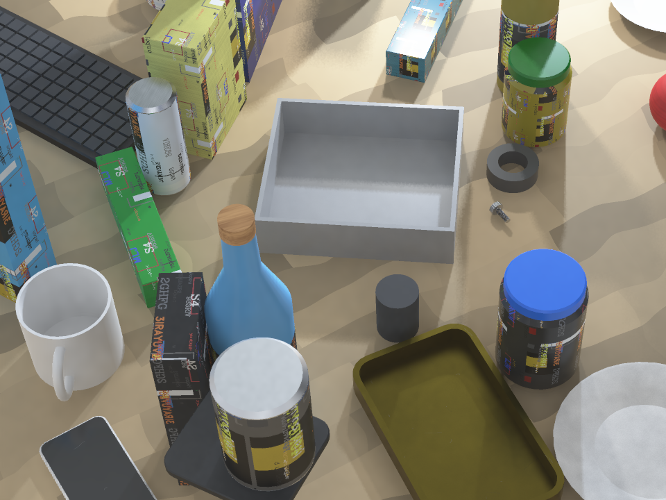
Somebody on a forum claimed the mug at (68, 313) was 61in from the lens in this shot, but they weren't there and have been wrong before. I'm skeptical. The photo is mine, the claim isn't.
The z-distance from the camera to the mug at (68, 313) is 59in.
